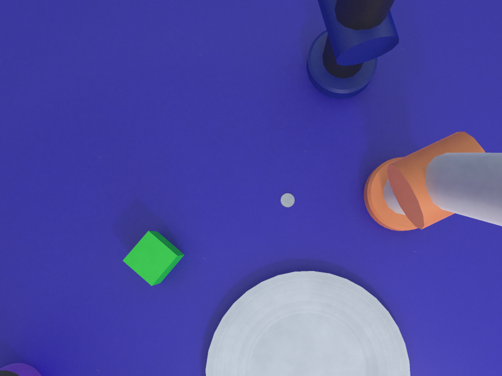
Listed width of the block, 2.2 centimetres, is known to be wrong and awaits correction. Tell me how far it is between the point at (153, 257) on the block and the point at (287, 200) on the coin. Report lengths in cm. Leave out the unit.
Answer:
19.6
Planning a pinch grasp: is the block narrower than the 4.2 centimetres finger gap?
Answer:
No.
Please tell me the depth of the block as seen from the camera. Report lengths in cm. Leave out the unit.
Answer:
65.7
